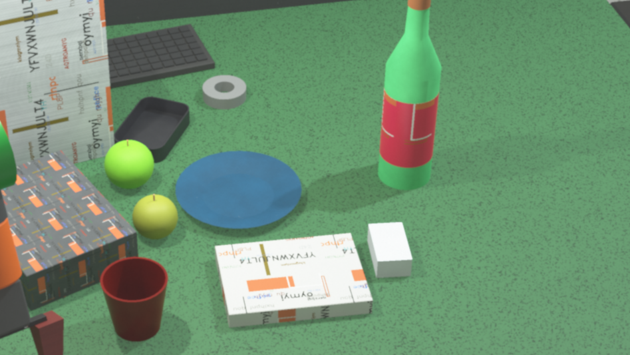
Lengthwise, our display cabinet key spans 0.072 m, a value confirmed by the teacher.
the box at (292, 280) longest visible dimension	0.2 m
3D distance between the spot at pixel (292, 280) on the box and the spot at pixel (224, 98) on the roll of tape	0.4 m
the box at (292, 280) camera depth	1.8 m
